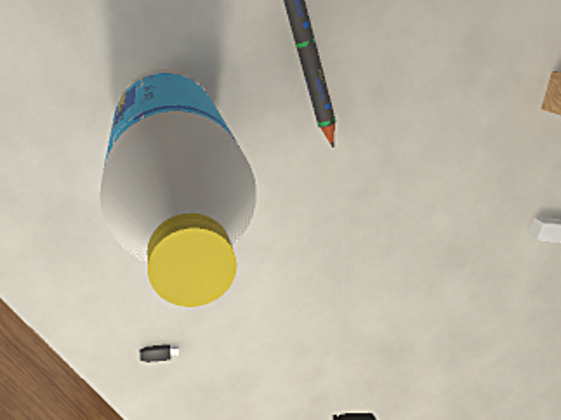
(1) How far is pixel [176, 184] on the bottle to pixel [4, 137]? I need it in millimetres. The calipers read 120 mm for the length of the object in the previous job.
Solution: 210 mm
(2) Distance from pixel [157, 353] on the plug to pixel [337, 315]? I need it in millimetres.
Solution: 156 mm
